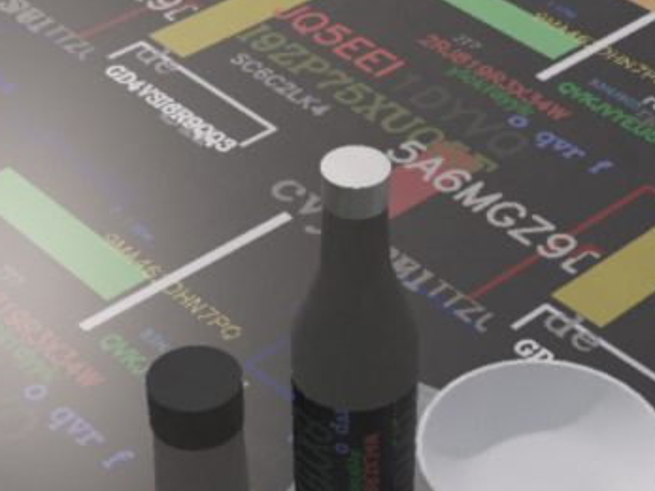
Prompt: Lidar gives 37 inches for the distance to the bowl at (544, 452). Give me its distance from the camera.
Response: 37 inches.

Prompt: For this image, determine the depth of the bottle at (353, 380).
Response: 31.2 inches.

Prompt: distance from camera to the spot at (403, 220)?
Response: 43.8 inches.

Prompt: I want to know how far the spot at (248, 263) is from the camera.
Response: 42.5 inches.

